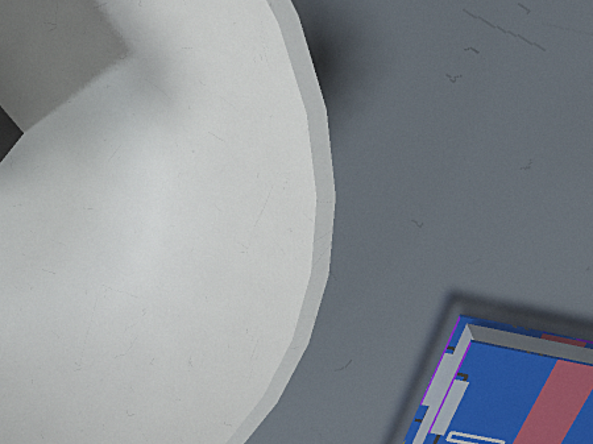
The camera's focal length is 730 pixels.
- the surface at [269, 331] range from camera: 134 mm.
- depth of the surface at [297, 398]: 181 mm.
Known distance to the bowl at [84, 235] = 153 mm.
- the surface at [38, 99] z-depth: 139 mm.
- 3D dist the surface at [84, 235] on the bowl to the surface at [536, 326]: 105 mm.
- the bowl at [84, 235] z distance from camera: 153 mm.
